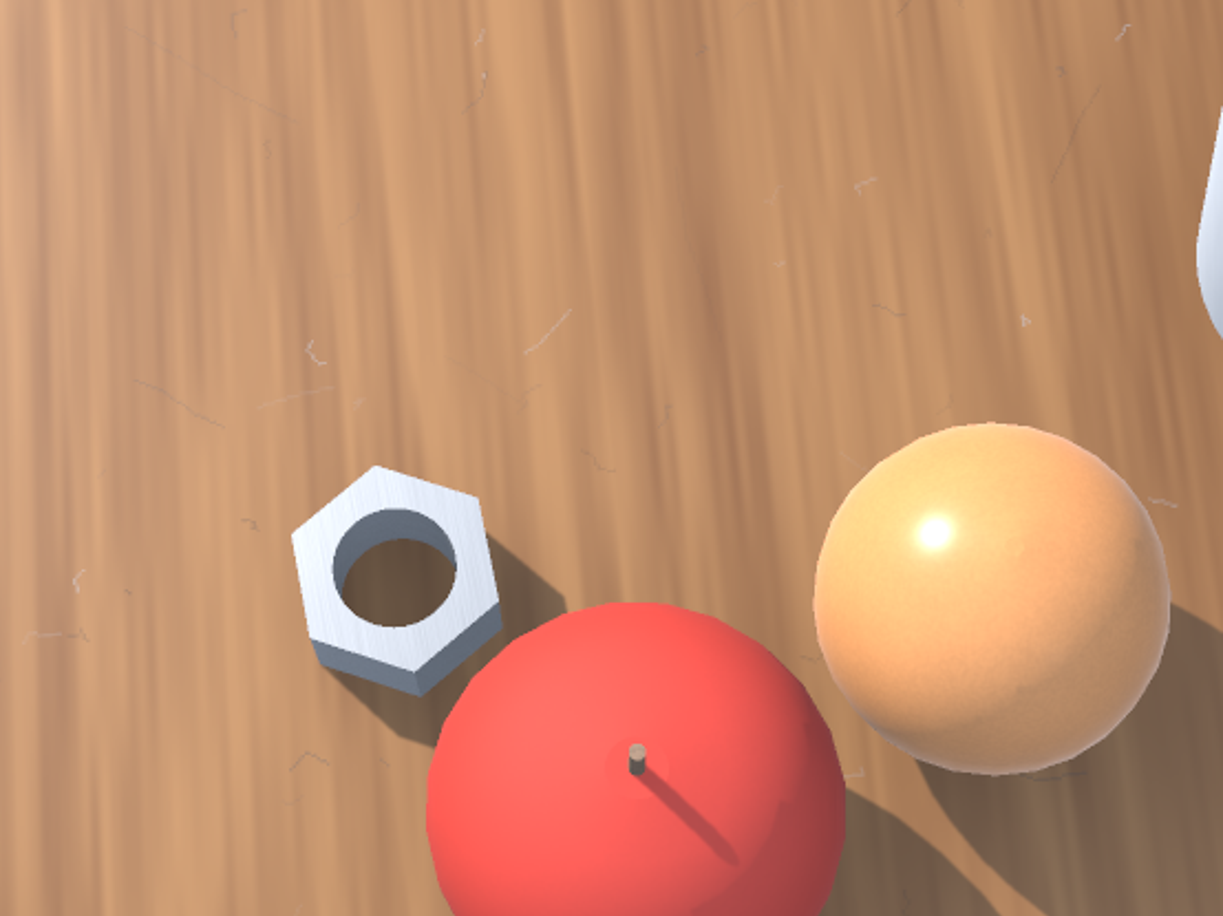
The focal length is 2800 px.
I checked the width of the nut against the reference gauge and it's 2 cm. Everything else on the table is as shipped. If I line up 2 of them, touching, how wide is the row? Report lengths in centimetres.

That comes to 4 cm.

